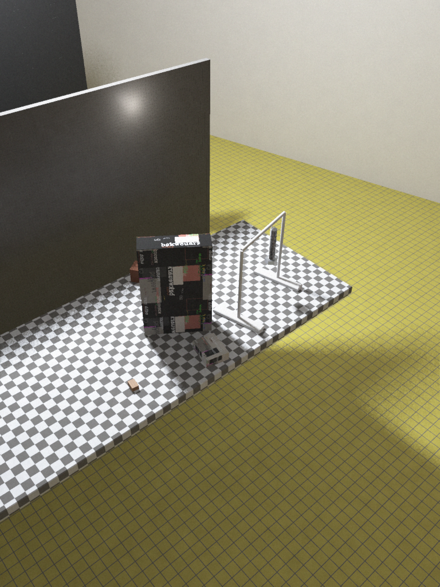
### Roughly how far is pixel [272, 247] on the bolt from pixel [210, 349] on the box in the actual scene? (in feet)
1.1

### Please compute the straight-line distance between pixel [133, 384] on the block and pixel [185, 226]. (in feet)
2.9

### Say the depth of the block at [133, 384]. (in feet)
4.7

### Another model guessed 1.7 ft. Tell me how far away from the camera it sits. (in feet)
4.7

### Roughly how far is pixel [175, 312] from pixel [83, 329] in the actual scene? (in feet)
0.9

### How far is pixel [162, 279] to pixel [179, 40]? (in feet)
10.9

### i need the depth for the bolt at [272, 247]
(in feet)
5.3

